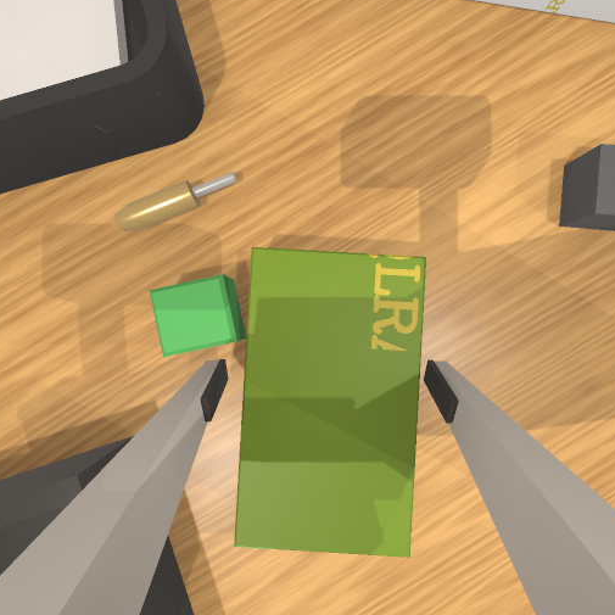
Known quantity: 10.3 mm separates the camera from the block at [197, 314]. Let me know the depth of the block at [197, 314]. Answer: 10.3 mm can't be right. It looks like about 10.3 cm.
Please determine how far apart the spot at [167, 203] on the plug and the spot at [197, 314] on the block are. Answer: approx. 4.6 cm
